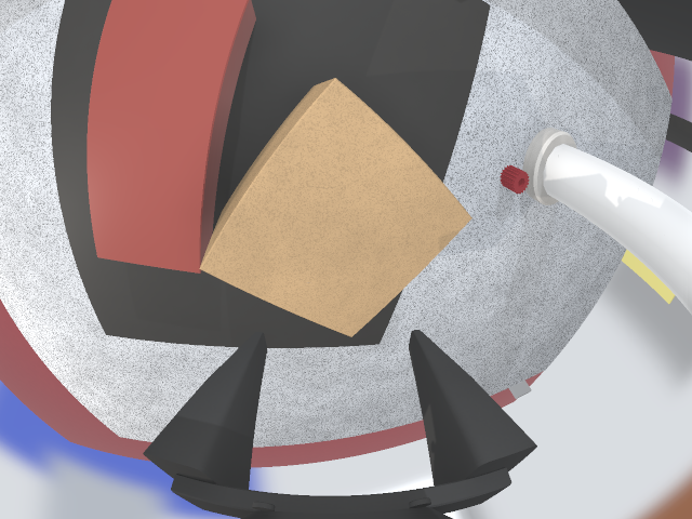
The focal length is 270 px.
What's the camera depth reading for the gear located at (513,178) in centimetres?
21.9 cm
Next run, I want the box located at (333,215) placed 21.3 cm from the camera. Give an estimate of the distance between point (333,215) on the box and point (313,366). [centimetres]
25.8 cm
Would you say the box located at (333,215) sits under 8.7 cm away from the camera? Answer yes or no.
no
